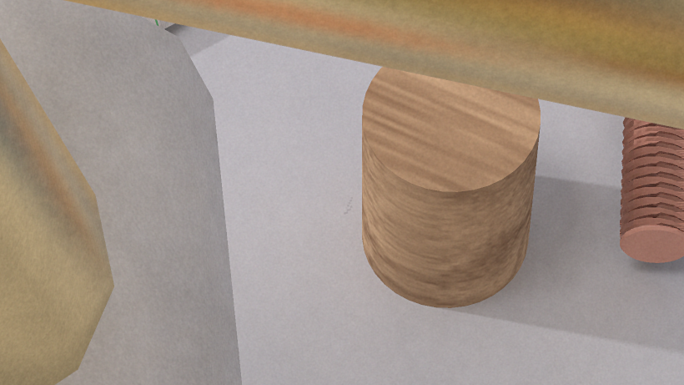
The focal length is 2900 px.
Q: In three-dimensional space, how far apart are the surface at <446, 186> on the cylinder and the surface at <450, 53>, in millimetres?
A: Just about 270 millimeters.
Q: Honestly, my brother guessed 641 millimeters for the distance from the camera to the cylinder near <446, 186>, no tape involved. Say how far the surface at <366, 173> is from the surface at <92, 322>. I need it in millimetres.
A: I get 175 millimeters.
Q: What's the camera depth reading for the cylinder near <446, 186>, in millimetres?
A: About 590 millimeters.
